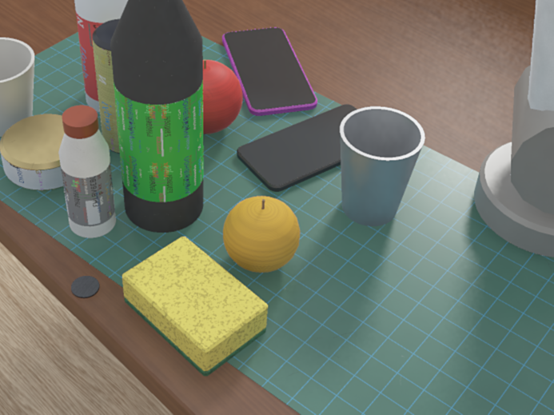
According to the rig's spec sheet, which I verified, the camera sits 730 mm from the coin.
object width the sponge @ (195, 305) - 72 mm
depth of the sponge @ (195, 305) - 677 mm
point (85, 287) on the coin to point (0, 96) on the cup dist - 222 mm
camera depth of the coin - 730 mm
